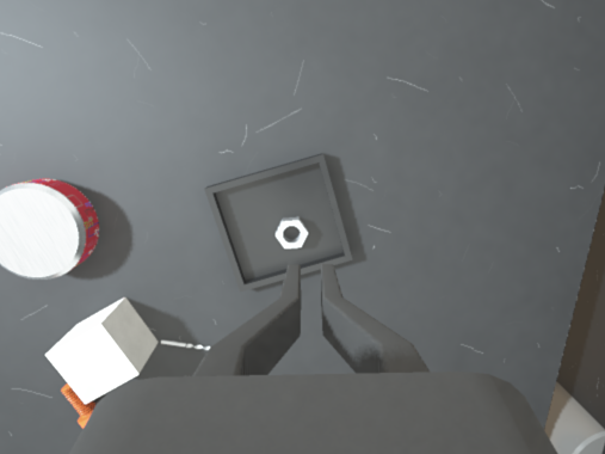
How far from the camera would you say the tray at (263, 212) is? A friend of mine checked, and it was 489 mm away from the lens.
489 mm from the camera.
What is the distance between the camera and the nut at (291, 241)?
It's 487 mm away.
